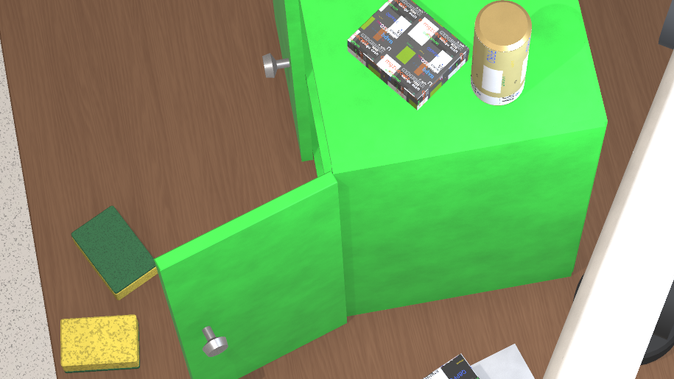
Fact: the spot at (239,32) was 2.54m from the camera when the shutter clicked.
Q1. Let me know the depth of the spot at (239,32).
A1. 2.54m.

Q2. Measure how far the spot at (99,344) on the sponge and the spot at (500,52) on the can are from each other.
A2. 0.67m.

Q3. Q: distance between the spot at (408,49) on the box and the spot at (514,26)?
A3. 0.14m.

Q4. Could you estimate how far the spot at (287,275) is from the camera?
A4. 2.17m.

